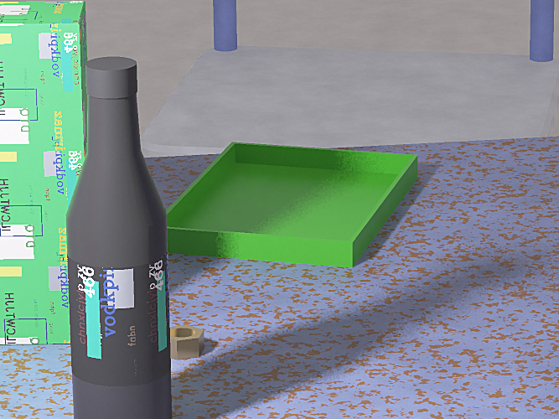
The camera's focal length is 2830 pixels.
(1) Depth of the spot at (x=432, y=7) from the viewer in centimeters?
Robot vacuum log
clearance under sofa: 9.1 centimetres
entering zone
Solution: 541 centimetres
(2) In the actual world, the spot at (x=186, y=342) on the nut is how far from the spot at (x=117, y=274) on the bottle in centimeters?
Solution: 18 centimetres
